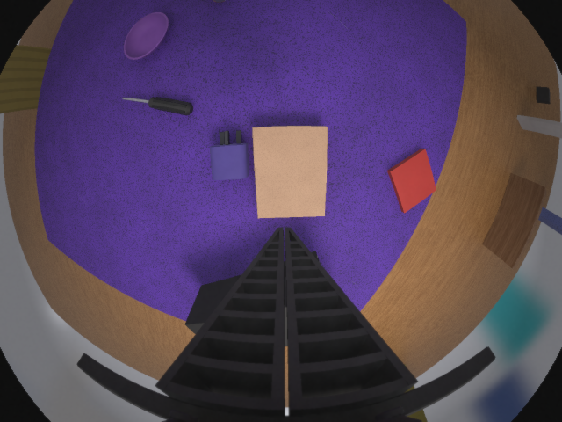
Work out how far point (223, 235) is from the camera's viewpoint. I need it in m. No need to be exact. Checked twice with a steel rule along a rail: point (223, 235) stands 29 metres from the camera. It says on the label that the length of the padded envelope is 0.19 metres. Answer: 29 metres can't be right. It looks like about 0.29 metres.
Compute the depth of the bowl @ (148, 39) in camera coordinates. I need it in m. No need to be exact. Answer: about 0.16 metres
